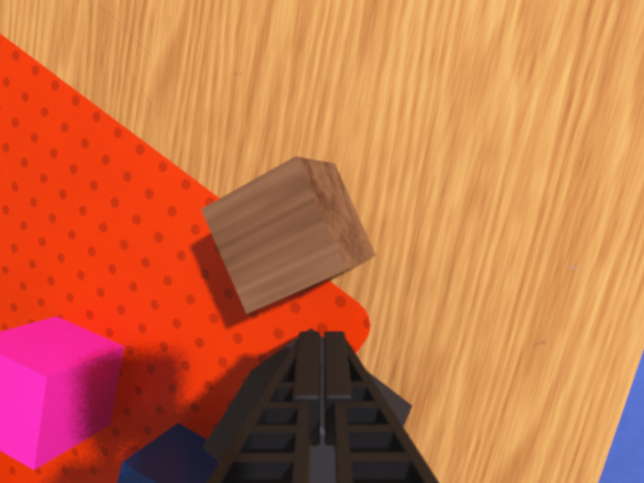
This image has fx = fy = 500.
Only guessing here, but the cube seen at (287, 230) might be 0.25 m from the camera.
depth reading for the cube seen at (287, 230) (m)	0.181
